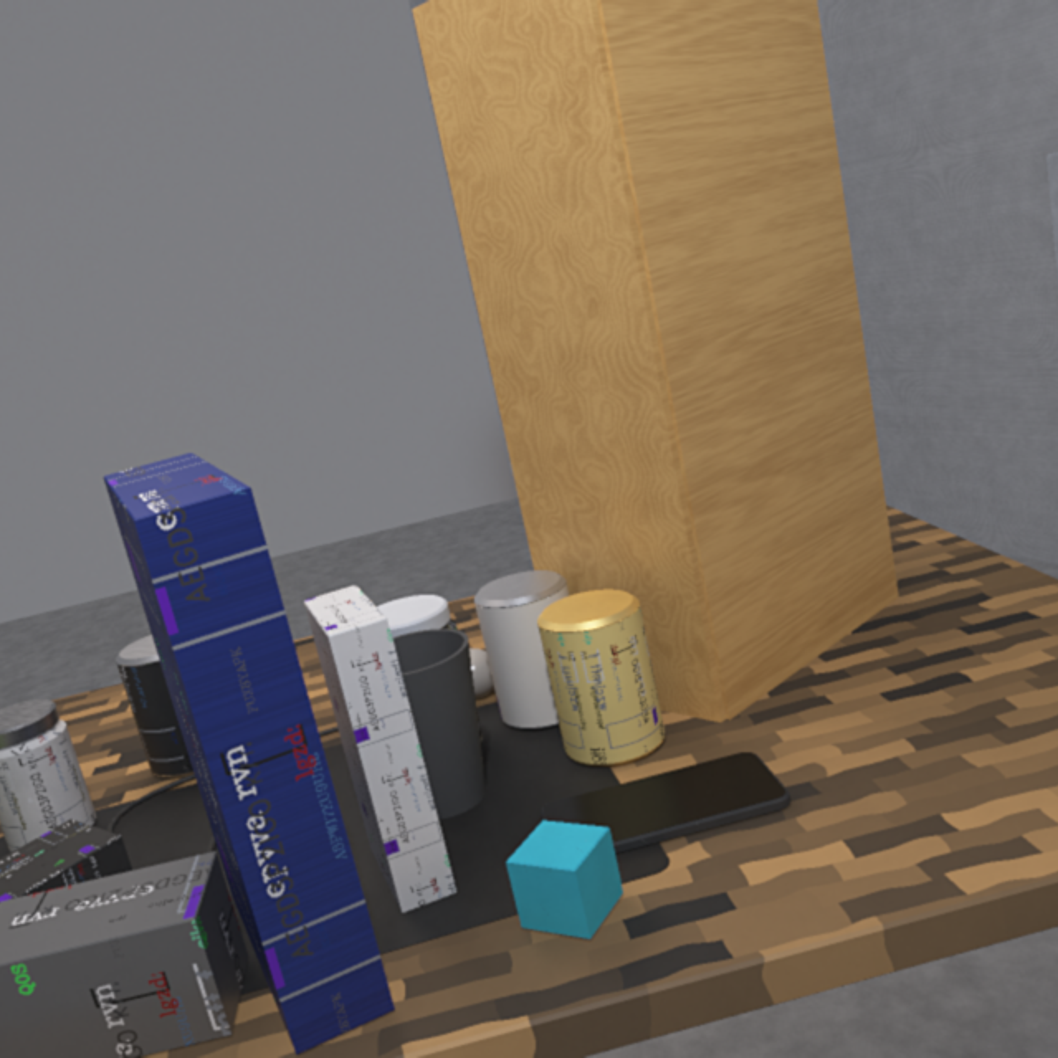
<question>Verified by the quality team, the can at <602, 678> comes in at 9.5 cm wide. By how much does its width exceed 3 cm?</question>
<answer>6.5 cm</answer>
